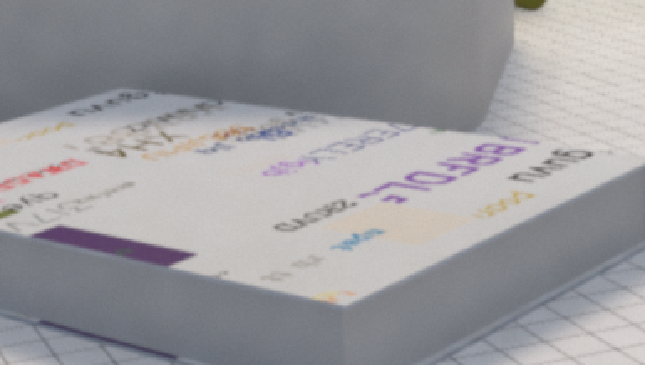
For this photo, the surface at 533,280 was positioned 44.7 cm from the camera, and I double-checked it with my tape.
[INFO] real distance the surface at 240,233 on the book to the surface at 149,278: 2.8 cm
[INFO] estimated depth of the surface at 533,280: 44.7 cm
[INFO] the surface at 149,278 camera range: 42 cm
